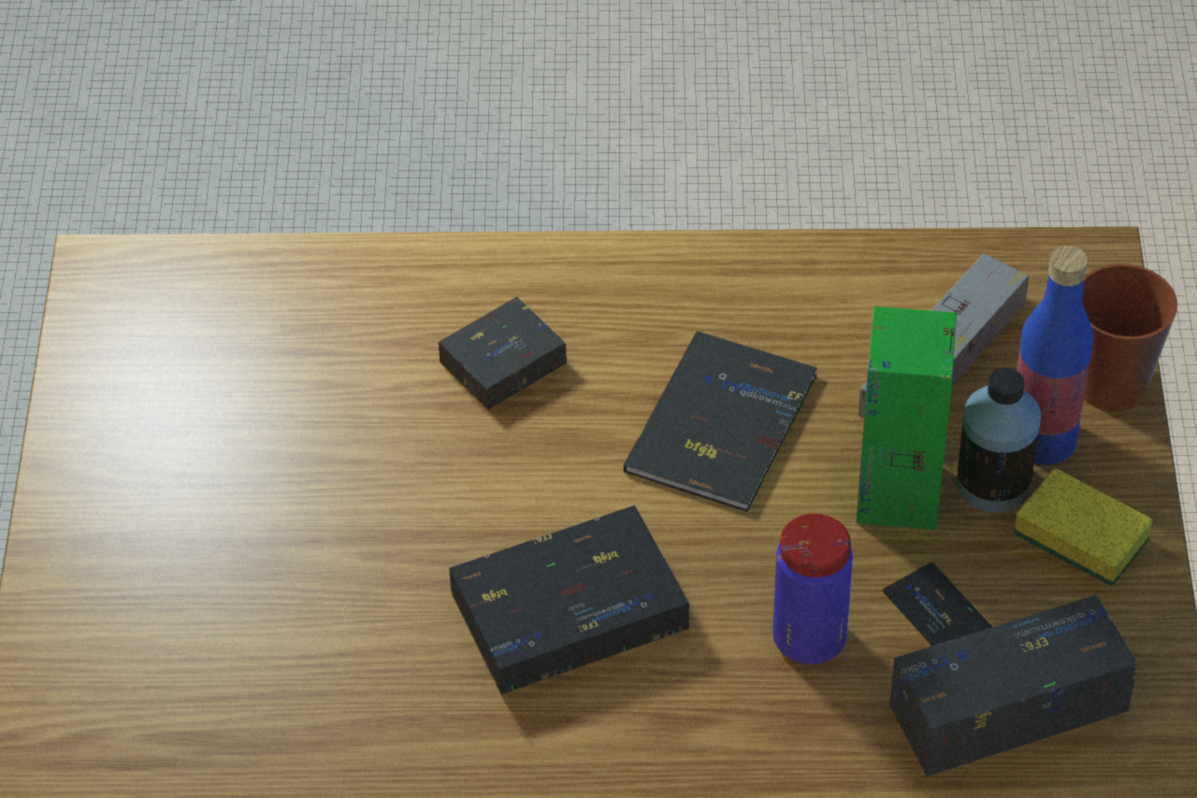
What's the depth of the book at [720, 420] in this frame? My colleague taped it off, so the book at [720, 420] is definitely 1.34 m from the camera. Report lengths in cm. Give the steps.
Depth ~ 134.0 cm, as given
There's nothing to calculate: the depth is 134.0 cm.
